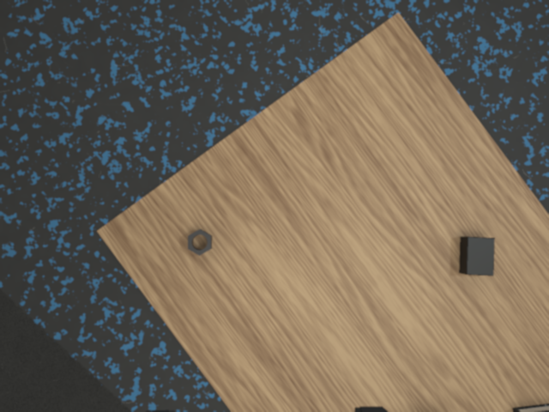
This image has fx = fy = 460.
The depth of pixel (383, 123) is 40.8 cm.
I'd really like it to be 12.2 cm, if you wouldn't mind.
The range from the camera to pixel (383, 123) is 40.8 cm.
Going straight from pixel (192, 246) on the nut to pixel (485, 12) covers 33.7 cm.
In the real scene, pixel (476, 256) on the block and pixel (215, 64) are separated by 28 cm, point to point.
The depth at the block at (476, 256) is 39.2 cm.
